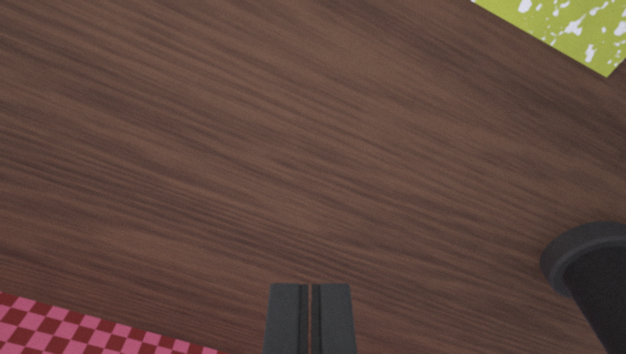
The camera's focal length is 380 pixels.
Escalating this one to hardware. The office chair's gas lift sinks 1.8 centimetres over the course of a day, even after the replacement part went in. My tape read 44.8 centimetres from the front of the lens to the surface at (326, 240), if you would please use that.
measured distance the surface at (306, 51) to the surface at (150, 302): 40.9 centimetres.
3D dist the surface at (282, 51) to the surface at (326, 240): 22.5 centimetres.
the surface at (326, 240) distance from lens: 44.8 centimetres.
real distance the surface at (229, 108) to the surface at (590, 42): 31.2 centimetres.
